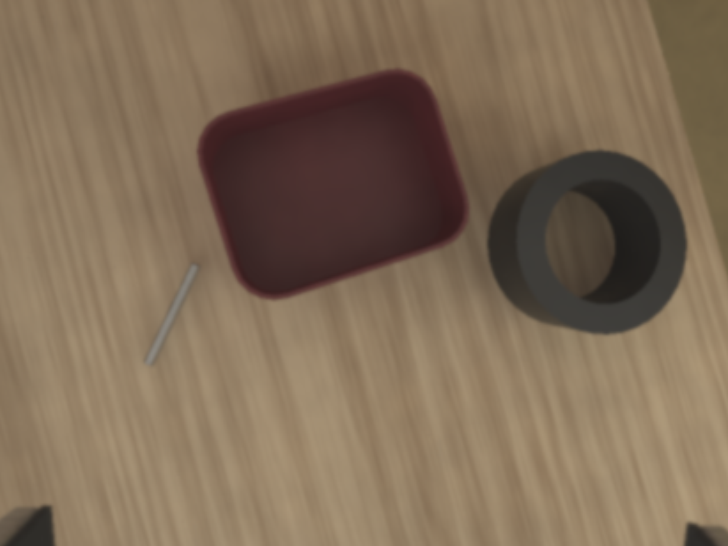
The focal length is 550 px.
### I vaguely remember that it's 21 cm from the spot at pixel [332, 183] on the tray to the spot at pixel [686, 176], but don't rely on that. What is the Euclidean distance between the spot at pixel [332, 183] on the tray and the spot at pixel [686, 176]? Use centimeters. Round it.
26 cm.

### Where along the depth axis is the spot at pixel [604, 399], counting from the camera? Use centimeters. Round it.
38 cm.

